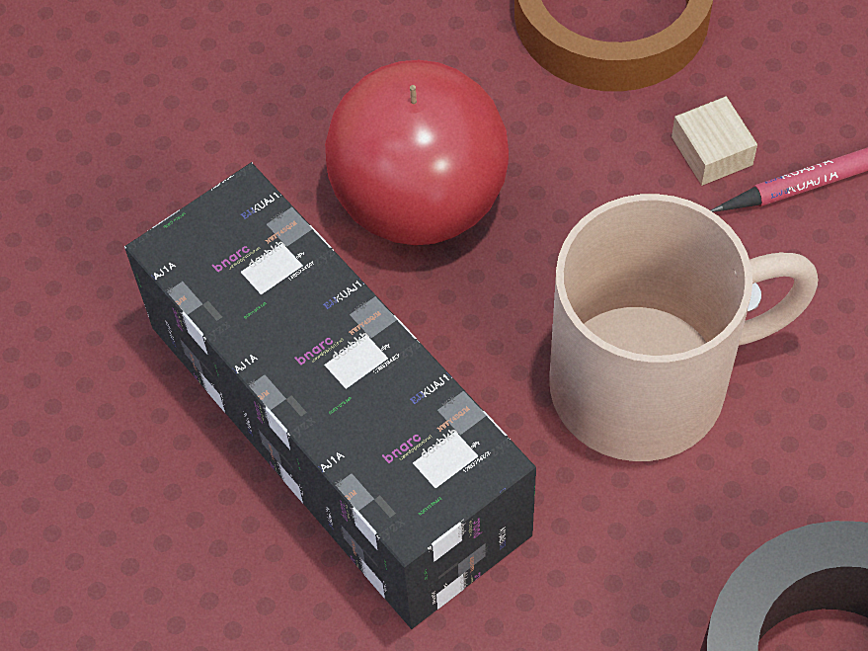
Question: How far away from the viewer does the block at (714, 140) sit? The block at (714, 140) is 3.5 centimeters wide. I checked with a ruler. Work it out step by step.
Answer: Actual span: about 3.5 cm, as given
Edges: (685, 158), (741, 122)
Apparent span = sqrt((741 - 685)^2 + (158 - 122)^2) = 67 px
Focal length: about 1770 px
Depth = focal length * actual span / apparent span = 1770 * 3.5 / 67 = 92.5 cm
